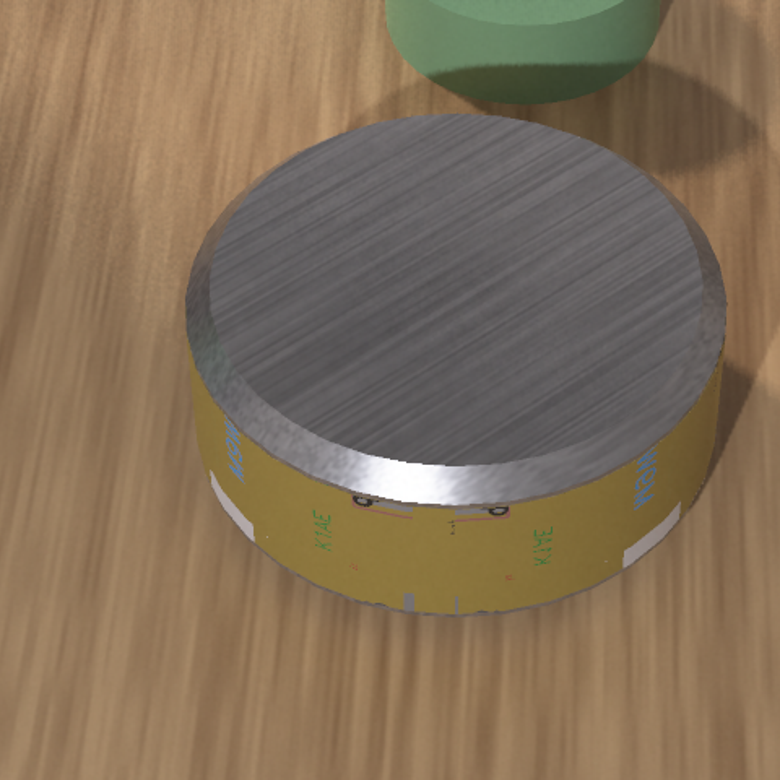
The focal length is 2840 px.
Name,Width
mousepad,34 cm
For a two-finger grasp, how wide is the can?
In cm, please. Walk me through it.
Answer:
Depth ≈ 43.7 cm
Edges: (189, 365), (722, 365)
Apparent span = 722 − 189 = 533 px
Physical span = depth × apparent span ÷ focal length = 43.7 × 533 ÷ 2840 = 8.2 cm
